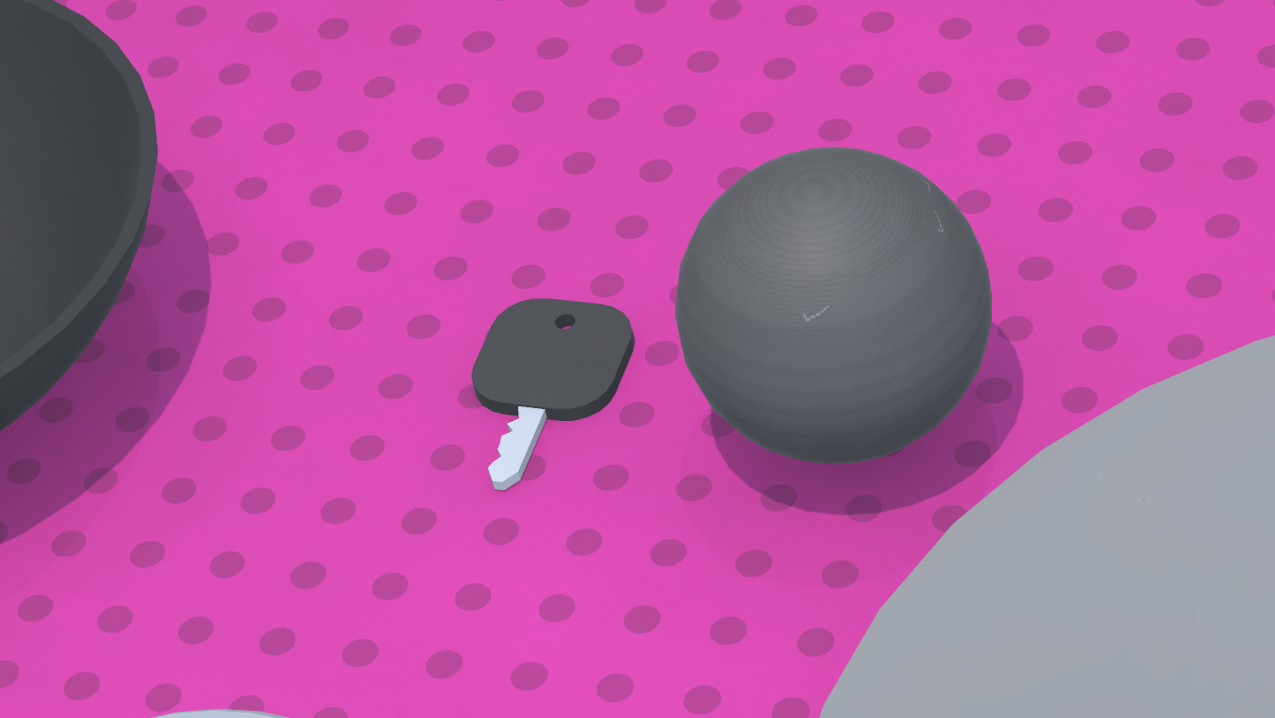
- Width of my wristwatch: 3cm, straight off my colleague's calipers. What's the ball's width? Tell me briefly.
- 5.6cm or so.
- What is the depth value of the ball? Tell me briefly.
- About 76.7cm from the camera.
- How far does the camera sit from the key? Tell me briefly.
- It's roughly 83.1cm from the lens.
